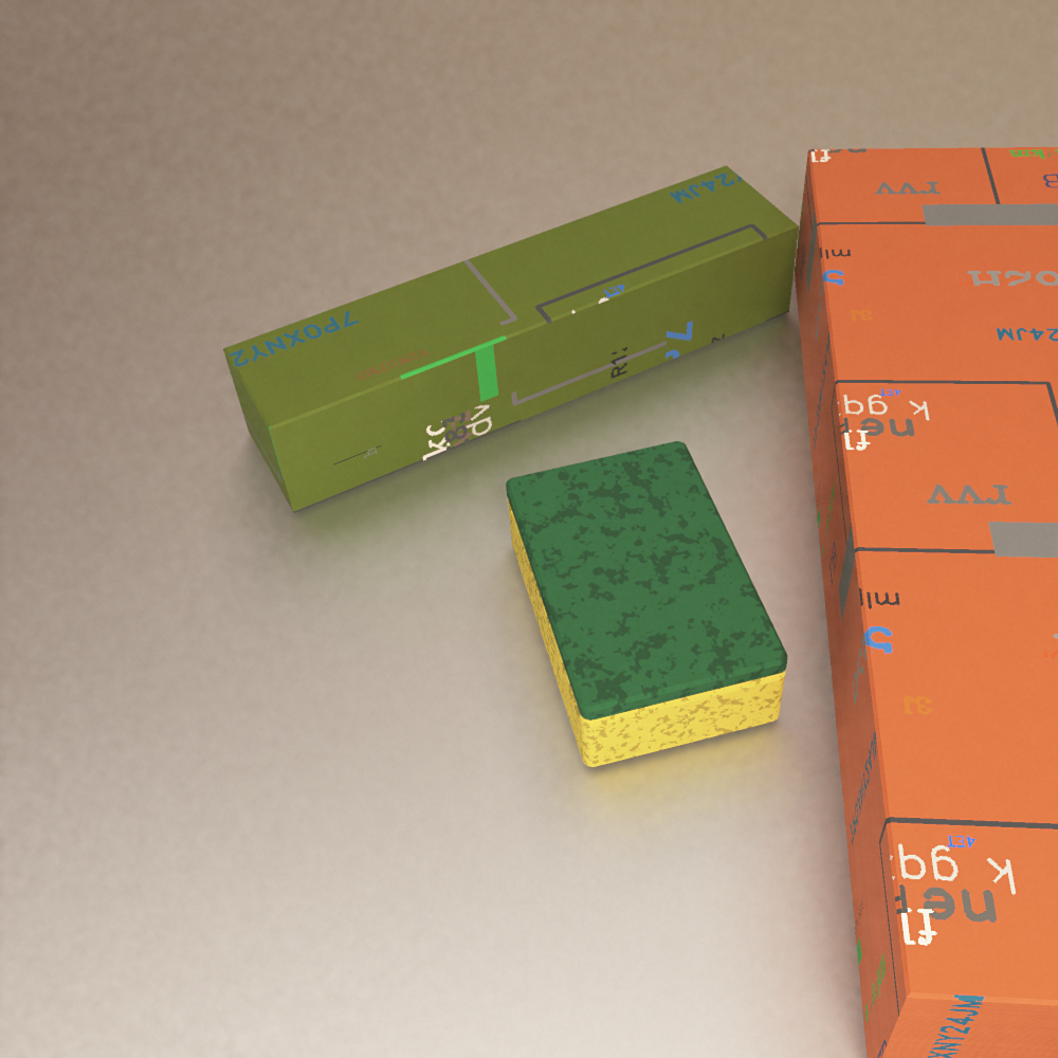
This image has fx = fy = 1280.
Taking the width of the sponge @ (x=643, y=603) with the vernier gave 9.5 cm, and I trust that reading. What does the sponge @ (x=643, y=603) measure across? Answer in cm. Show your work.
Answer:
Actual size ≈ 9.5 cm (from the question)
So the width is 9.5 cm.
